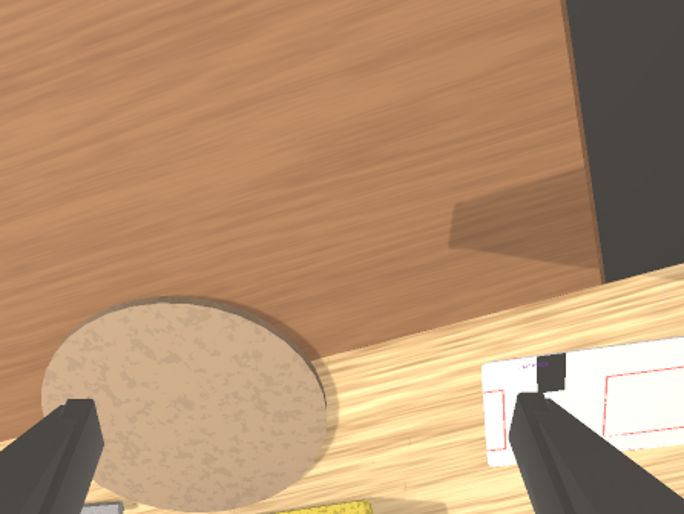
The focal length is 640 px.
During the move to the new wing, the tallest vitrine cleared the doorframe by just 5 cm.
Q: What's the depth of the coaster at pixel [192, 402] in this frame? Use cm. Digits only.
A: 23.1
